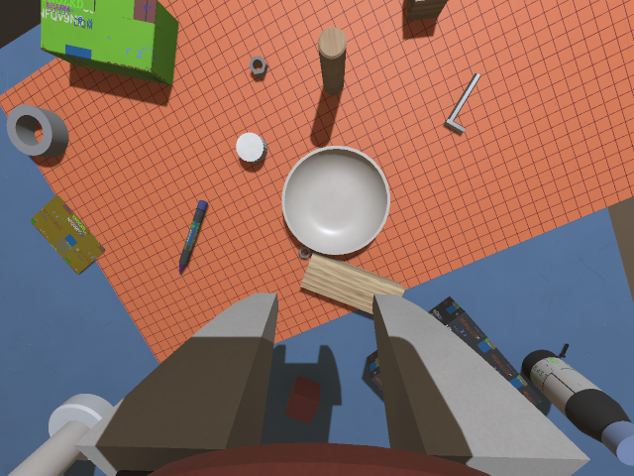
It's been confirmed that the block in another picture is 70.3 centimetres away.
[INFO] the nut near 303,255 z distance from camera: 31.6 centimetres
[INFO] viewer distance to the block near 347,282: 30 centimetres
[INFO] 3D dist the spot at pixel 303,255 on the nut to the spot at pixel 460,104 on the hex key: 22.6 centimetres
